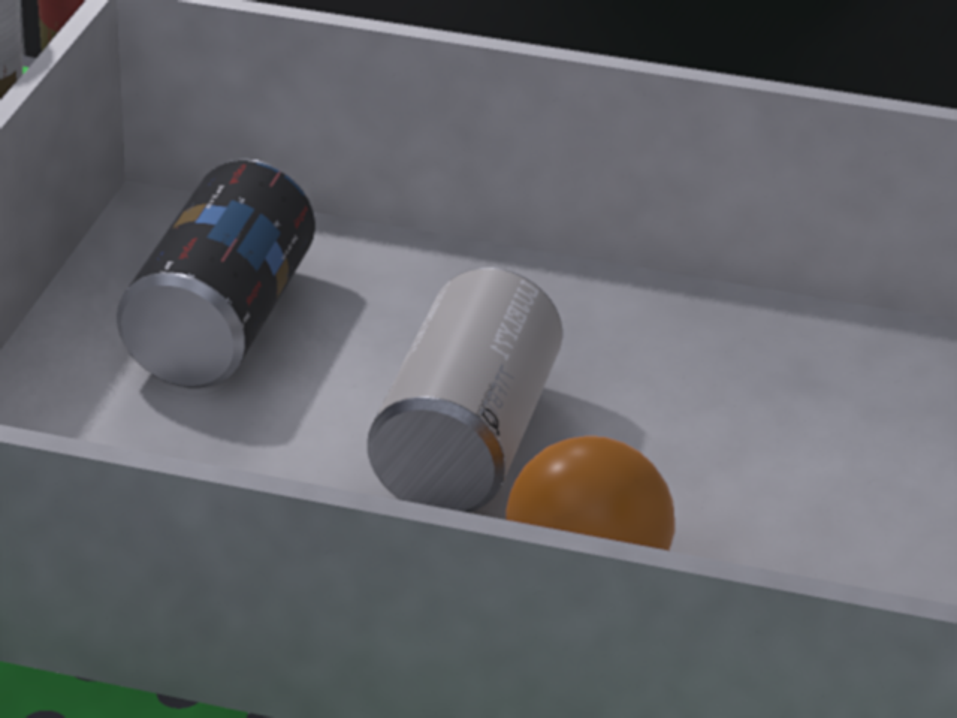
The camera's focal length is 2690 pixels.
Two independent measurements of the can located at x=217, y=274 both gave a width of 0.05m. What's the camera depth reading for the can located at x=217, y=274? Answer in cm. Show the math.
Physical size ≈ 5.0 cm (as stated)
Edge pixels: (163, 237), (271, 309)
Size in pixels = √((271 - 163)² + (309 - 237)²) = 130 px
Depth = focal length × physical size / size in pixels = 2690 × 5.0 / 130 = 103.5 cm
